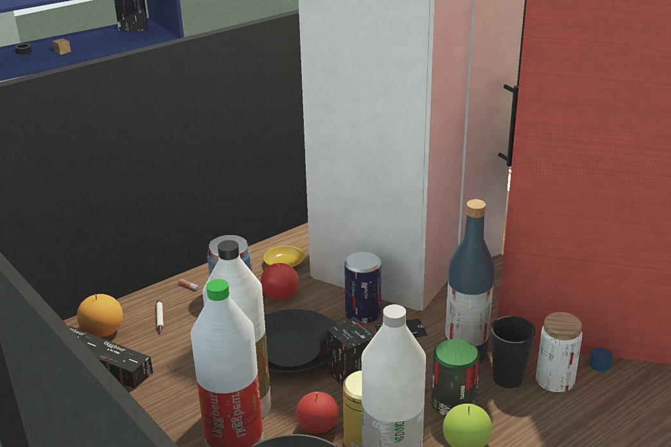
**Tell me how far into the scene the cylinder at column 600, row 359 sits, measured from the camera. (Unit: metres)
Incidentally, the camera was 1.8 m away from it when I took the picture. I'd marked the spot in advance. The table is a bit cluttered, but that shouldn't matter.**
1.8

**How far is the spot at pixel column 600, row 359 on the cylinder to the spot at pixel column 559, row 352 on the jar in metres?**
0.14

